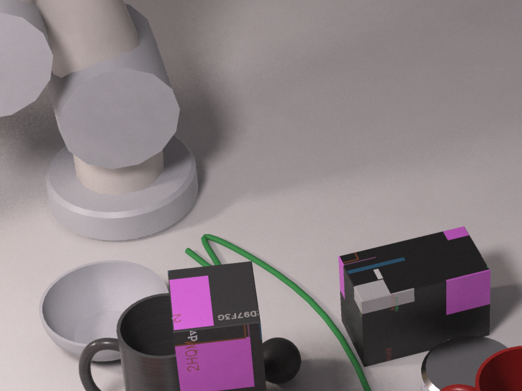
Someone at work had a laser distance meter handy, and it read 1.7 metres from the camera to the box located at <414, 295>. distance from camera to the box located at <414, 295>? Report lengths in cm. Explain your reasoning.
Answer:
Depth = 170.0 cm (as stated)
There's nothing to calculate: the depth is 170.0 cm.
